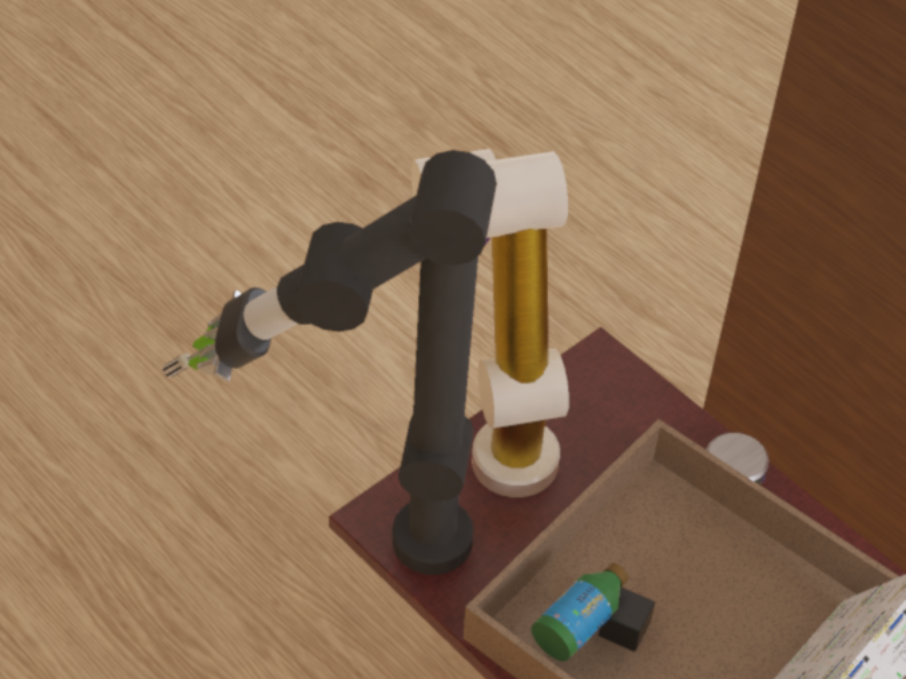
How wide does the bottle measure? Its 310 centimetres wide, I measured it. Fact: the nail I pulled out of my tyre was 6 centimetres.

I think there's been a mix-up: it looks like 6 centimetres, not 310 centimetres.

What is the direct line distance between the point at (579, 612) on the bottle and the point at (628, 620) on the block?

9 centimetres.

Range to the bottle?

218 centimetres.

